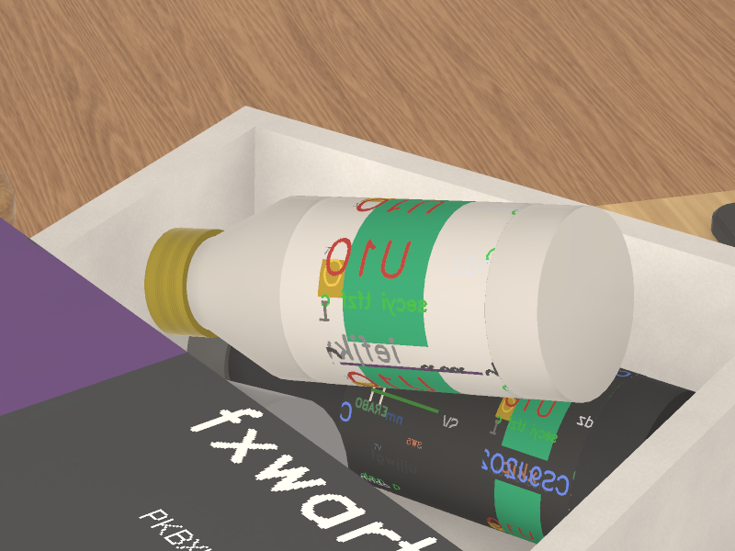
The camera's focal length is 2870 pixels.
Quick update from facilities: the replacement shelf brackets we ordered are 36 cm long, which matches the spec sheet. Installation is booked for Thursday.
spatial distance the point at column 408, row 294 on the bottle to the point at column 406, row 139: 233 cm.
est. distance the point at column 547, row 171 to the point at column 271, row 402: 236 cm.
